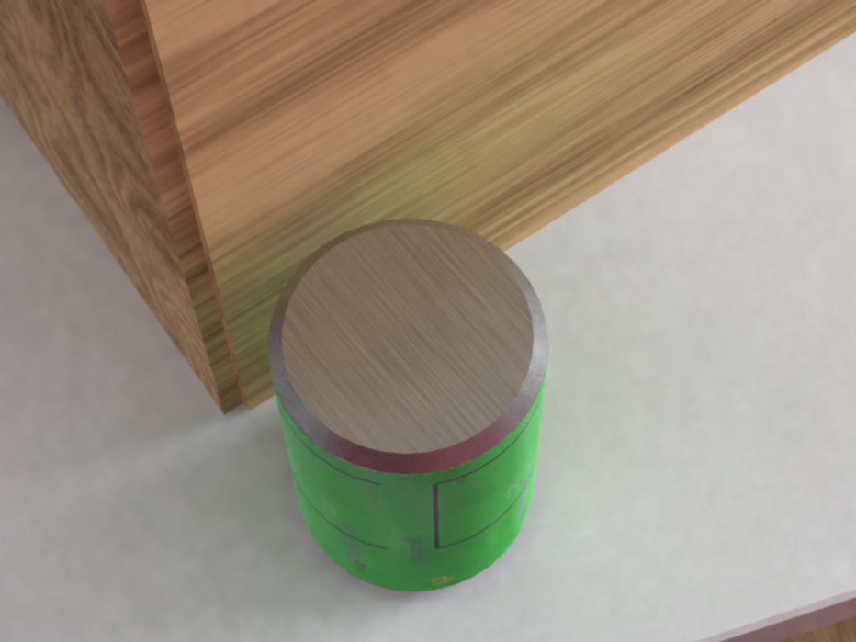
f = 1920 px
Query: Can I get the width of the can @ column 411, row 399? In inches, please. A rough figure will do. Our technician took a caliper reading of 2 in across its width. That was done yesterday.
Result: 2 in
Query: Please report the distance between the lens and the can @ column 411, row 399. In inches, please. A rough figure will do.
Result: 14 in
